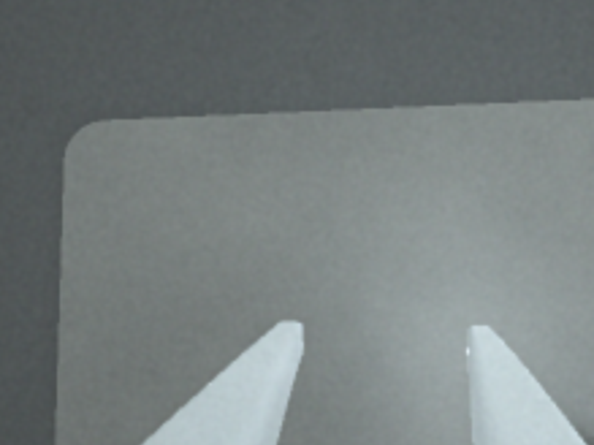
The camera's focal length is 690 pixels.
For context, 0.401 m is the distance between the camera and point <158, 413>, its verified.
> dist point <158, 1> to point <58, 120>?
0.092 m.
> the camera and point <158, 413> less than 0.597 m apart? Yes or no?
Yes.
